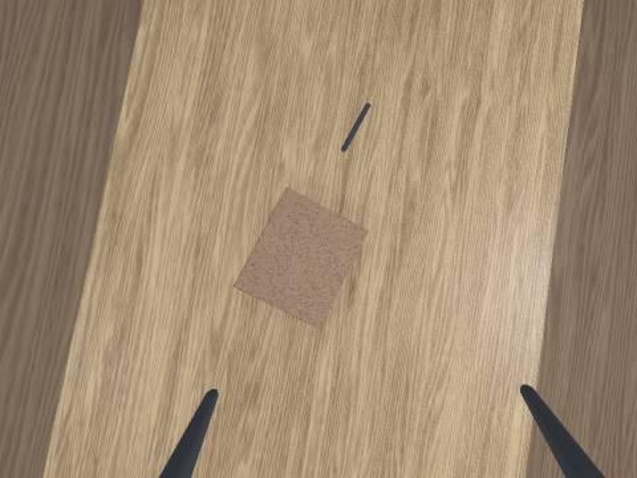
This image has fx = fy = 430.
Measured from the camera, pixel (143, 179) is 0.46 metres away.
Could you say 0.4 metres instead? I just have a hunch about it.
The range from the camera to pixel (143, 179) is 0.46 metres.
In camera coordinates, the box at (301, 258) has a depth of 0.44 metres.
